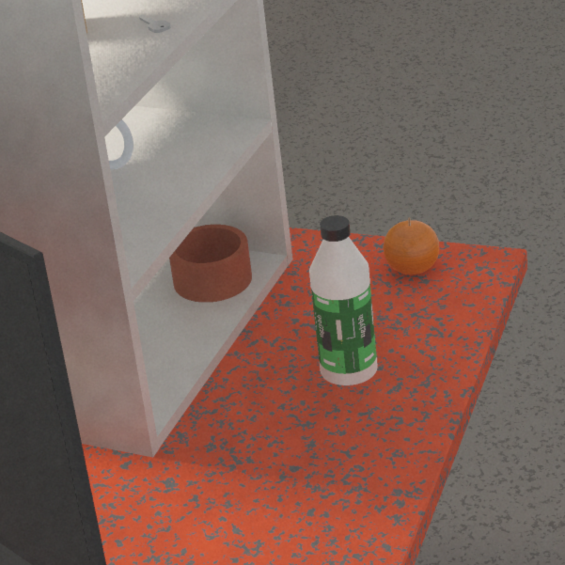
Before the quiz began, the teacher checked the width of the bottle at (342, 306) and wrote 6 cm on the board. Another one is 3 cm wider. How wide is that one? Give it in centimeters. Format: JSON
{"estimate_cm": 9}

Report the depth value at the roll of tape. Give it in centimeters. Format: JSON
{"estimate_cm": 192}

